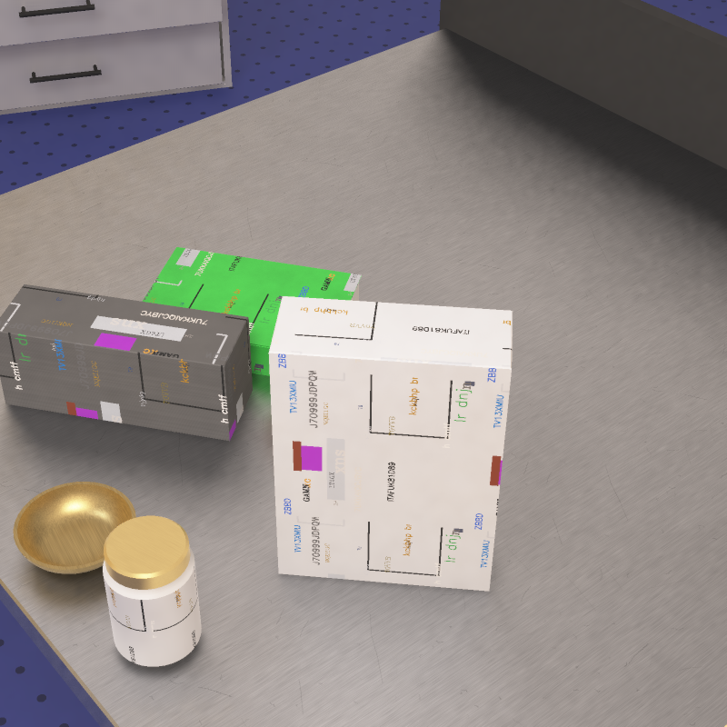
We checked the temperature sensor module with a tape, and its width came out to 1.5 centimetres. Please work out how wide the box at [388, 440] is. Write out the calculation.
Depth ≈ 91.8 cm
Edges: (273, 436), (503, 451)
Size in pixels = √((503 - 273)² + (451 - 436)²) = 230 px
Focal length ≈ 1360 px
Actual size = depth · size in pixels / focal length = 91.8 · 230 / 1360 = 15.5 cm
